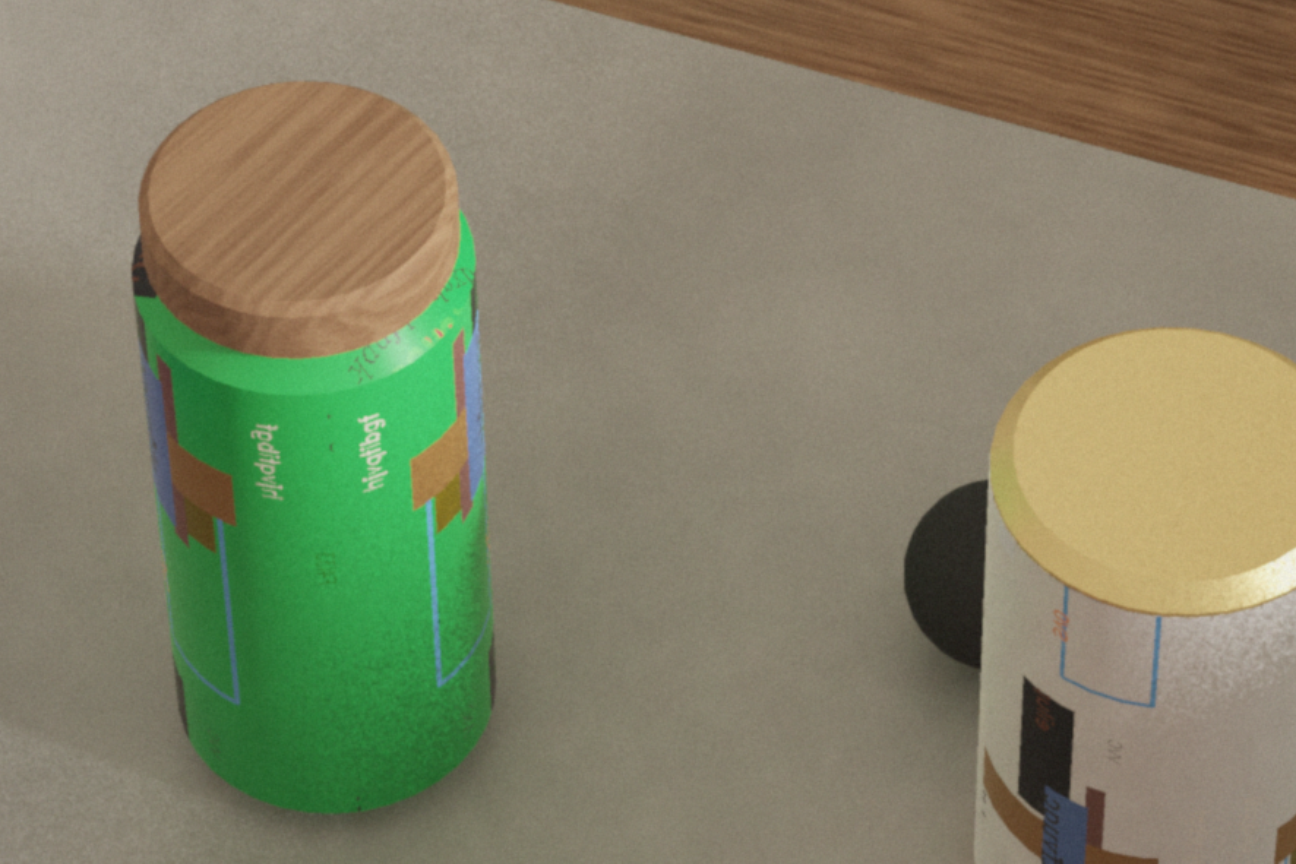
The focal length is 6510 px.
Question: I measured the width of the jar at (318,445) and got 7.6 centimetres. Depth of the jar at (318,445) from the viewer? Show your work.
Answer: True size ≈ 7.6 cm (as stated)
Endpoints: (152, 462), (483, 432)
Size in the image = √((483 - 152)² + (462 - 432)²) = 332 px
Depth = focal length · true size / size in the image = 6510 · 7.6 / 332 = 149.0 cm
